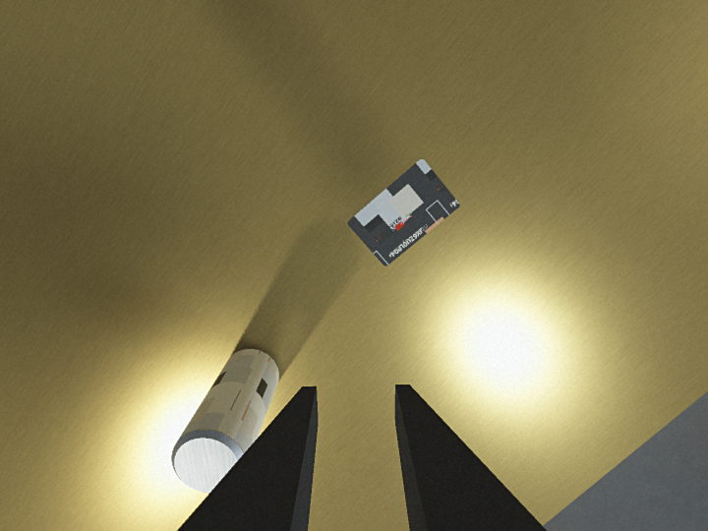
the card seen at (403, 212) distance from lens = 15.7 inches
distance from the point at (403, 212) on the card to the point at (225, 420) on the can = 8.7 inches
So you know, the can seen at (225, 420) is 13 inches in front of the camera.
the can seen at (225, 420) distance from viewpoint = 13 inches
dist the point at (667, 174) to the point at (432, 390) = 11.2 inches
